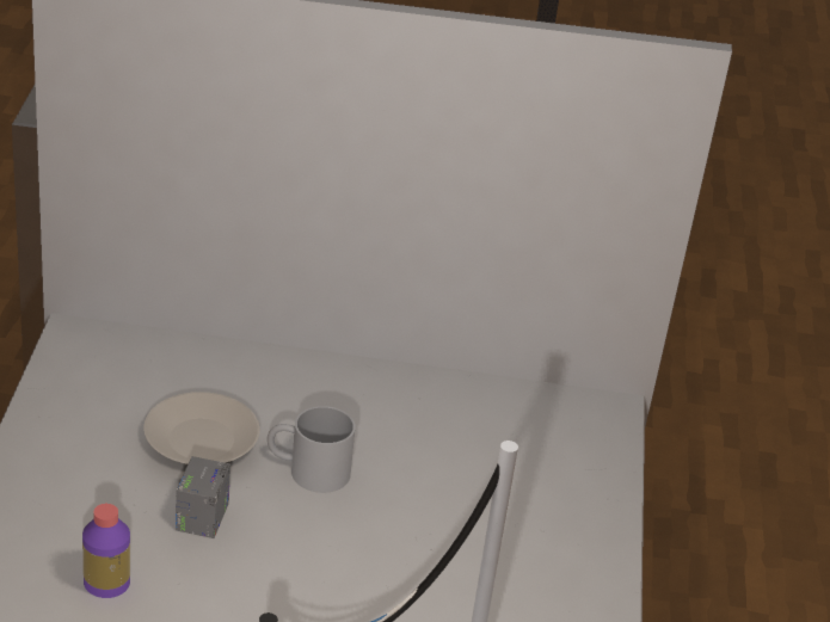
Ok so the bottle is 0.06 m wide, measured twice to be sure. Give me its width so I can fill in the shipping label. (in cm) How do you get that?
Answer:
Physical size = 6.0 cm (from the question)
So the width is 6.0 cm.
